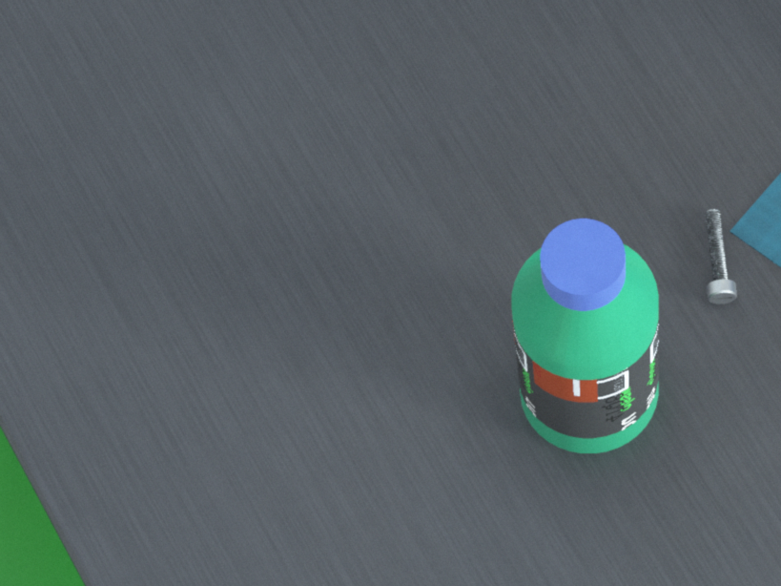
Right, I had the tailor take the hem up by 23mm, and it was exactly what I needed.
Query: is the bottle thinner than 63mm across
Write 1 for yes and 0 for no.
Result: 1
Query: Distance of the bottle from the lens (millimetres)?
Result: 1117
